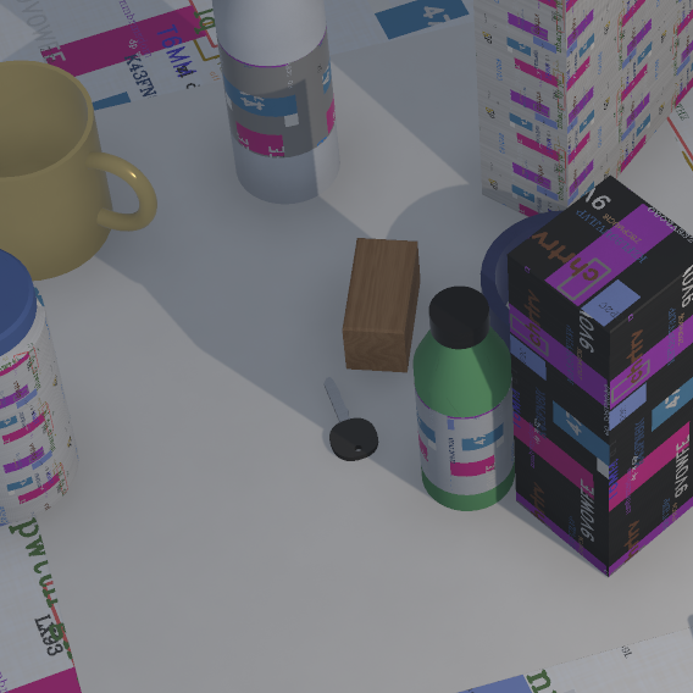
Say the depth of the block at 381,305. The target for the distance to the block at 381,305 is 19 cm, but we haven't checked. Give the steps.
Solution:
Physical size ≈ 3.7 cm
Opposite edges: (347, 300), (415, 310)
Size in the image = √((415 − 347)² + (310 − 300)²) = 69 px
Focal length ≈ 3030 px
Distance from the camera = focal length × physical size ÷ size in the image = 3030 × 3.7 ÷ 69 = 162.5 cm
